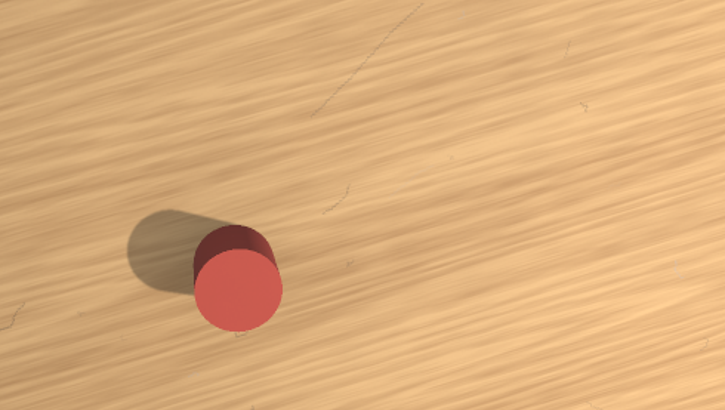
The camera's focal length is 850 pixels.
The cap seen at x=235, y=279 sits 253 mm from the camera.
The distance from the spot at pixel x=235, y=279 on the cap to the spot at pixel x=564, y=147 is 119 mm.
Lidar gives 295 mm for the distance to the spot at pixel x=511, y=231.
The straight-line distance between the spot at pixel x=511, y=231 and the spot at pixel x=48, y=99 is 158 mm.
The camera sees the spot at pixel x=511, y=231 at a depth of 295 mm.
